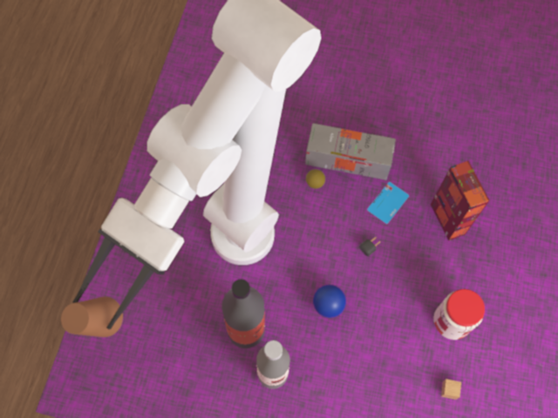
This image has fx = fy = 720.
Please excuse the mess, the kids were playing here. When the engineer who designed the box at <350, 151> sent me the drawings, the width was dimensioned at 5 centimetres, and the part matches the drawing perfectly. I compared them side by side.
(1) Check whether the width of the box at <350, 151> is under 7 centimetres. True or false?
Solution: true
